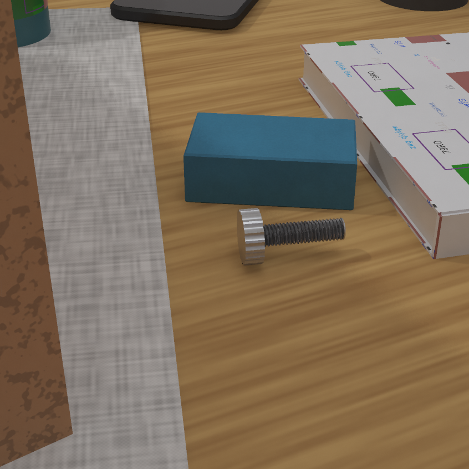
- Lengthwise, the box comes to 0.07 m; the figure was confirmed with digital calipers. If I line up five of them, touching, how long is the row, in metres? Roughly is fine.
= 0.35
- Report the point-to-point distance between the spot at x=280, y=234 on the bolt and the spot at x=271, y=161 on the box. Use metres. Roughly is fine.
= 0.04
